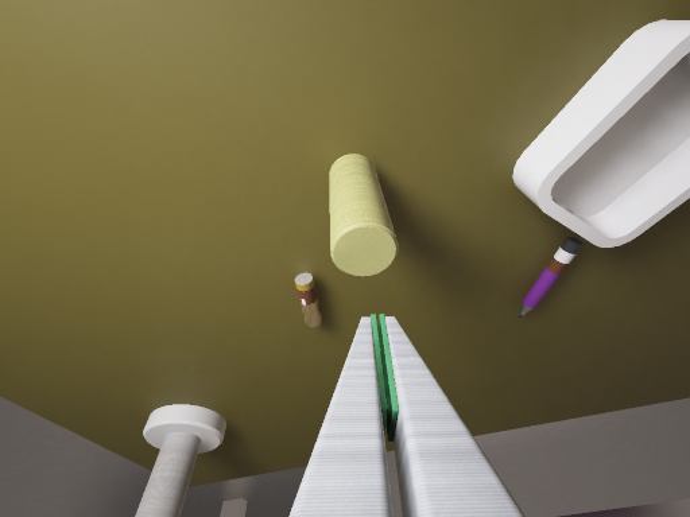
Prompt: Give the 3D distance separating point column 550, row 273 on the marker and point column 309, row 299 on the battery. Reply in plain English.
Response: The Euclidean distance from point column 550, row 273 on the marker to point column 309, row 299 on the battery measures 19.2 cm.

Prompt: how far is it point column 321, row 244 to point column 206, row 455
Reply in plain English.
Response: The 3D distance between point column 321, row 244 and point column 206, row 455 comes to 41.2 cm.

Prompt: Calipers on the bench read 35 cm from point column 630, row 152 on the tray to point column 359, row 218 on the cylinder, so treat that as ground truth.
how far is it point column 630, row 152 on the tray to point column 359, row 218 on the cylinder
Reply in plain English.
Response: In the real scene, point column 630, row 152 on the tray and point column 359, row 218 on the cylinder are separated by 35 cm, point to point.

